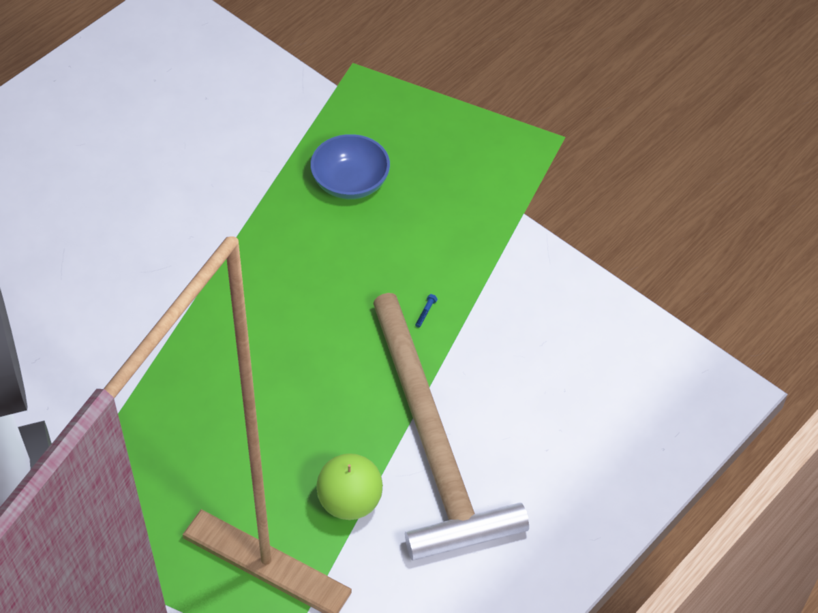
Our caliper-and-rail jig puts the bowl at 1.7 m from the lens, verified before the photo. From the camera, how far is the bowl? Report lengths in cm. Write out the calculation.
Depth ~ 170.0 cm (as stated)
Answer: 170.0 cm
